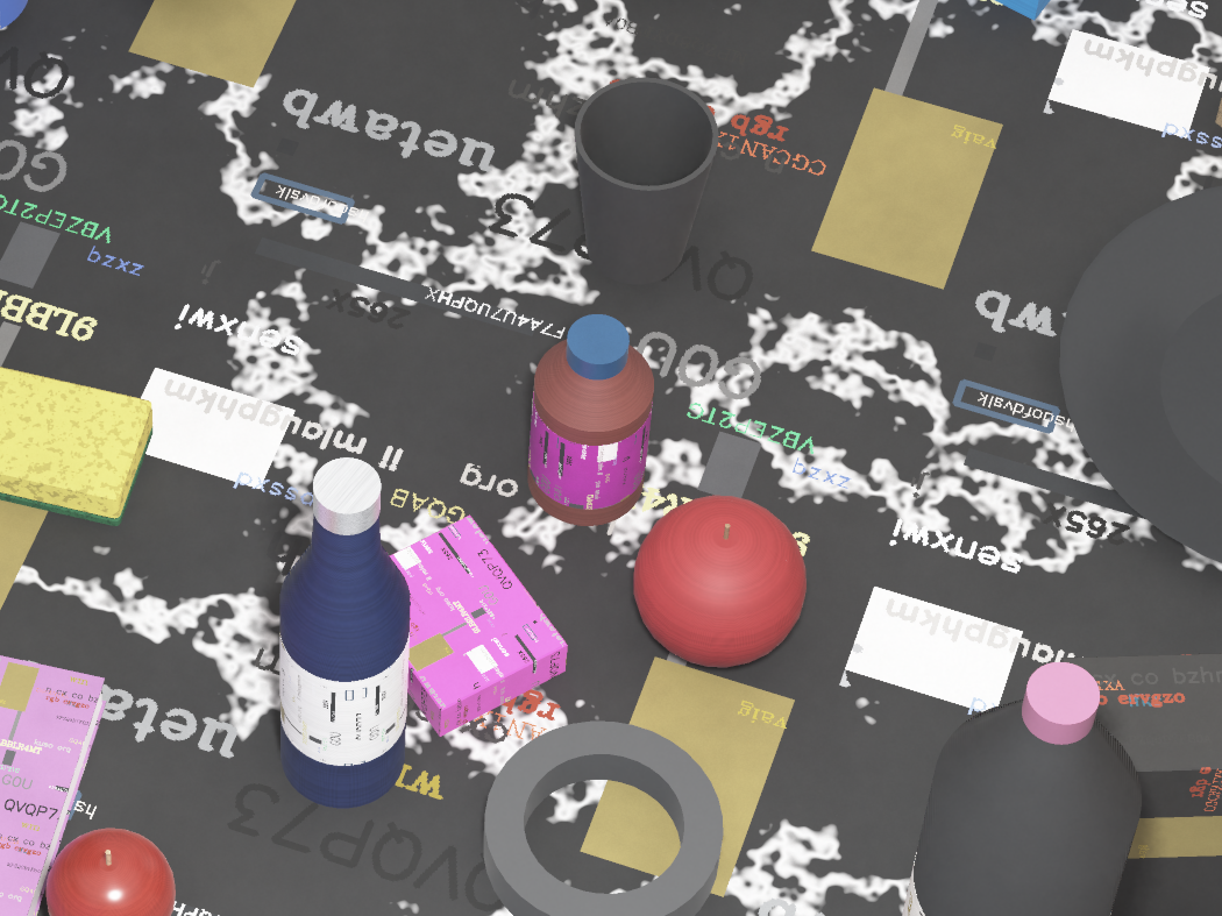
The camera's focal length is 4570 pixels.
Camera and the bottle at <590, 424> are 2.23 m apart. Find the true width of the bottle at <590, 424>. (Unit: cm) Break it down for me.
Depth ≈ 223.0 cm (given)
Endpoints: (532, 415), (649, 425)
Size in pixels = √((649 - 532)² + (425 - 415)²) = 117 px
Actual size = depth × size in pixels / focal length = 223.0 × 117 / 4570 = 5.7 cm
